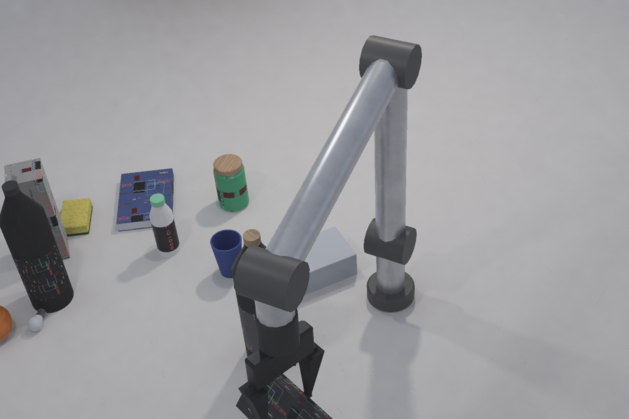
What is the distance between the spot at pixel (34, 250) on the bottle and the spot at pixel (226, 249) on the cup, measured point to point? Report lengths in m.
0.39 m

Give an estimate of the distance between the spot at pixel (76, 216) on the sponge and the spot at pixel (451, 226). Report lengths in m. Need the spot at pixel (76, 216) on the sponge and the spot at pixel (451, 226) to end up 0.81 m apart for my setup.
0.84 m

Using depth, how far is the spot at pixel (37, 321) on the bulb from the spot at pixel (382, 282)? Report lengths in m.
0.7 m

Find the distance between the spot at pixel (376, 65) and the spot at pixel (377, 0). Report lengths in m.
1.38 m

